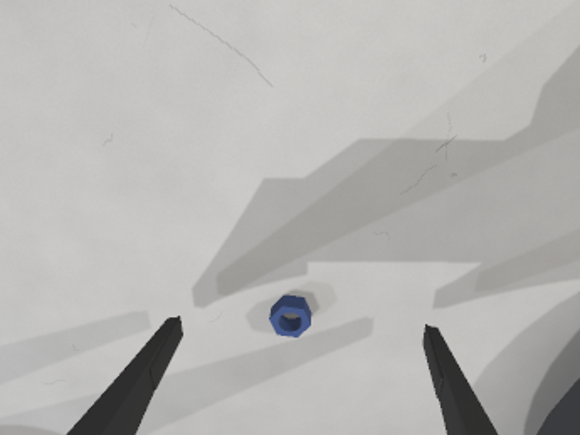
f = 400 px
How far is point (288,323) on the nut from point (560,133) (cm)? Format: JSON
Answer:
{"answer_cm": 13.8}
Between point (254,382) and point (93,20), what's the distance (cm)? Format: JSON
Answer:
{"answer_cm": 17}
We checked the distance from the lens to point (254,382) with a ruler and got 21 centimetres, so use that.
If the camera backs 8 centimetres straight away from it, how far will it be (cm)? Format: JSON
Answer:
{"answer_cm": 29}
